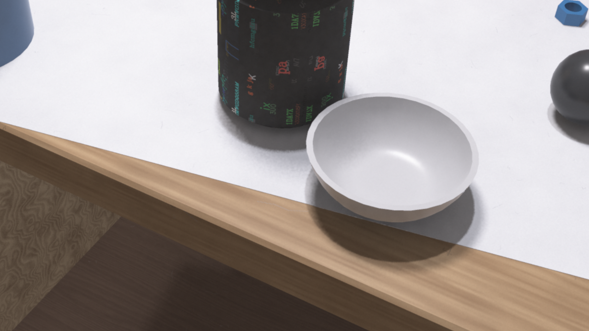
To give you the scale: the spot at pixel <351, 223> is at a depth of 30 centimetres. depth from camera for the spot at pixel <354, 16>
39.2 centimetres

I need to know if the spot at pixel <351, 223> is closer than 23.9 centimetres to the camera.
No

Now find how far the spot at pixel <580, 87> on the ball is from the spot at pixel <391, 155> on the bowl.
7.7 centimetres

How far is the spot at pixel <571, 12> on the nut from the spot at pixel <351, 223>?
16.7 centimetres

